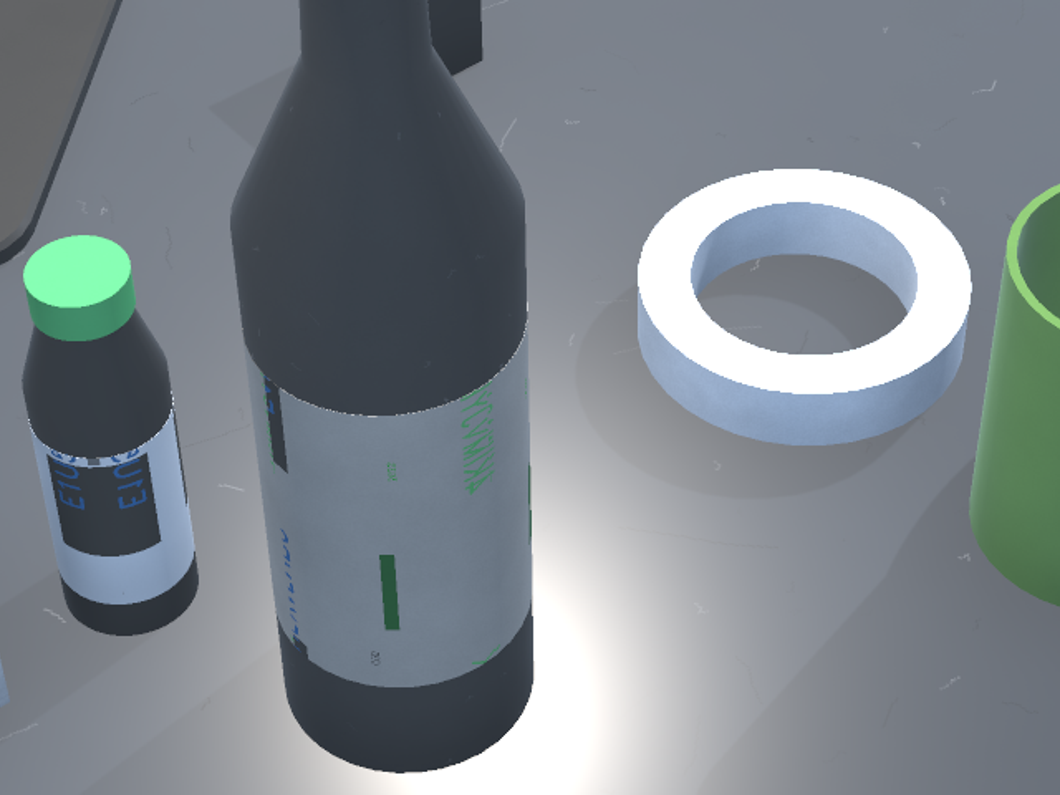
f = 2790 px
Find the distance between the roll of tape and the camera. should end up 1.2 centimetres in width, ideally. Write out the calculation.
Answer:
Real size ~ 10.9 cm
Edges: (638, 307), (968, 307)
Size in the image = 968 - 638 = 330 px
Distance from the camera = focal length * real size / size in the image = 2790 * 10.9 / 330 = 92.2 cm
